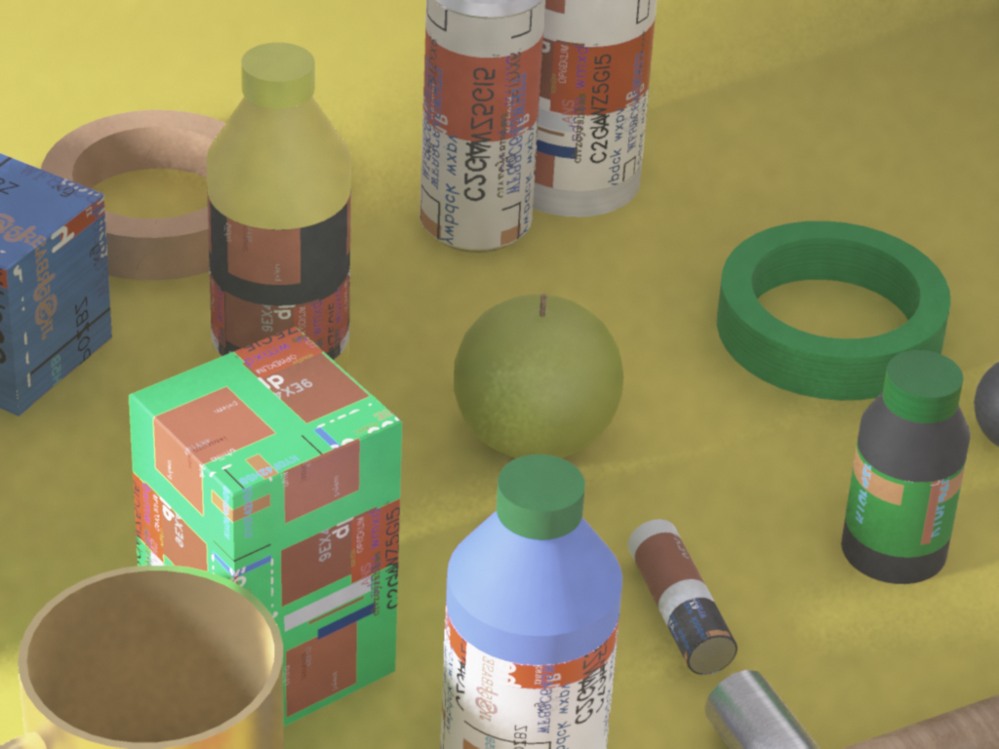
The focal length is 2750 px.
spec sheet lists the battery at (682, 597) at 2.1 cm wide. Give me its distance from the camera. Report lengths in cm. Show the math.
Actual size = 2.1 cm, as given
Endpoints: (658, 609), (705, 585)
Apparent size = sqrt((705 - 658)**2 + (609 - 585)**2) = 53 px
Depth = focal length * actual size / apparent size = 2750 * 2.1 / 53 = 109.0 cm
